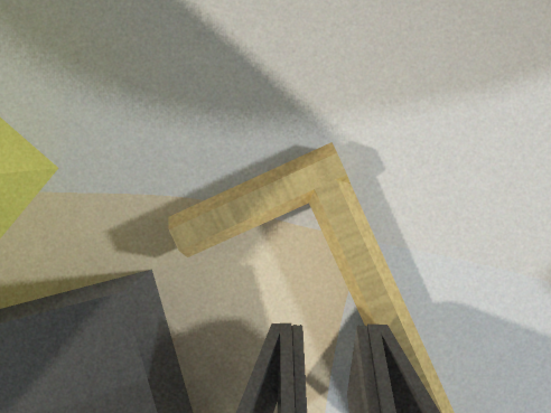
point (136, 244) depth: 0.111 meters
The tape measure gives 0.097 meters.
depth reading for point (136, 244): 0.097 meters
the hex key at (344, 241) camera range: 0.089 meters
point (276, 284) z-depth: 0.096 meters
